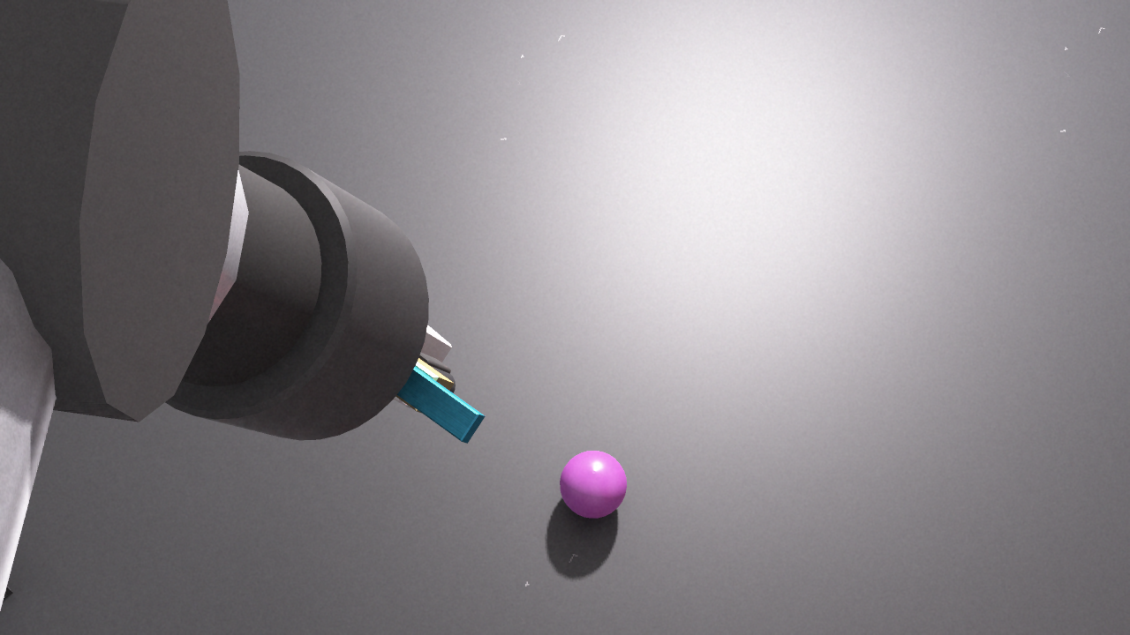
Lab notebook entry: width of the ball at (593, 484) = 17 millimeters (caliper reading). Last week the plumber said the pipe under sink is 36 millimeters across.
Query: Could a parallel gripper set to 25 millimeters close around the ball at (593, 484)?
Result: yes
